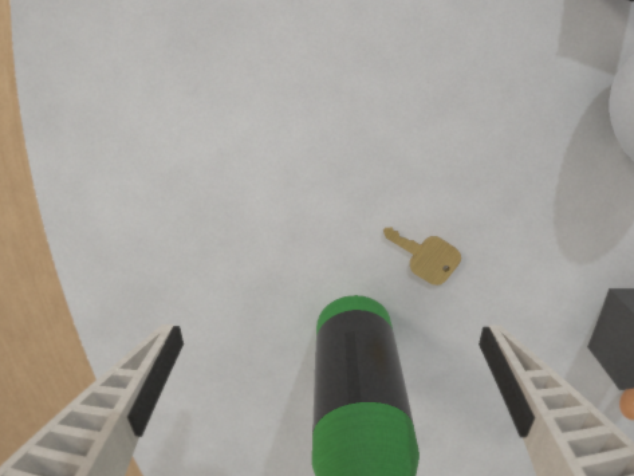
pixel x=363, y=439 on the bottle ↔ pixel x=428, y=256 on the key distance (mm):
107
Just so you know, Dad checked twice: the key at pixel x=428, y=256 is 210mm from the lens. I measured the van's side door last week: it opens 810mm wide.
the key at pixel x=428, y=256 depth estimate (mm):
210
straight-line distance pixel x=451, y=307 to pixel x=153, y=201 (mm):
170
